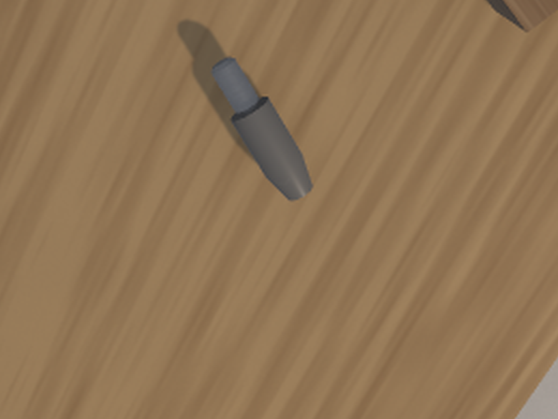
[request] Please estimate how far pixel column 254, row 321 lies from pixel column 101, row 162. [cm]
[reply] 4.9 cm
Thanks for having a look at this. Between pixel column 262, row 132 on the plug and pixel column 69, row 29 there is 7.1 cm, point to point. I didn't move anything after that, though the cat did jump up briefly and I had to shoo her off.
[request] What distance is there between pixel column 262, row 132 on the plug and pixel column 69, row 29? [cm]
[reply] 7.1 cm
